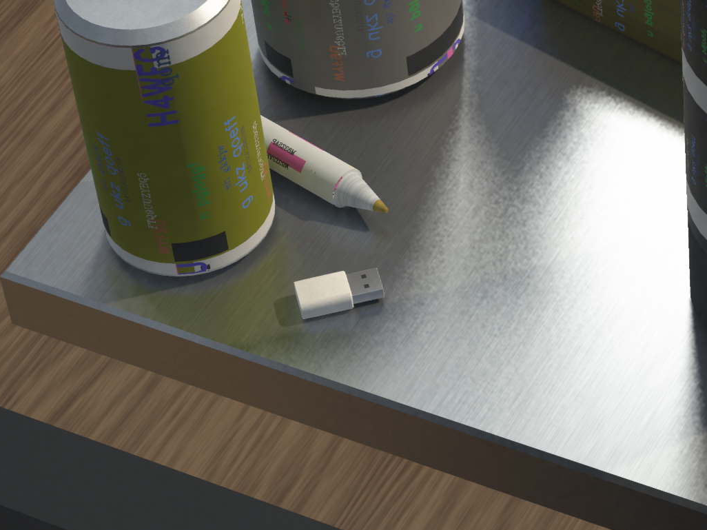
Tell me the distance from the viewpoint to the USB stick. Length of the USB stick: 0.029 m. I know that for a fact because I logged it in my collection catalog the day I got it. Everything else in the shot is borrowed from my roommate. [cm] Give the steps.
Physical span = 2.9 cm, as given
Endpoints: (298, 300), (381, 282)
Span in pixels = √((381 − 298)² + (300 − 282)²) = 85 px
Focal length ≈ 2940 px
Depth = focal length × physical span / span in pixels = 2940 × 2.9 / 85 = 100.3 cm
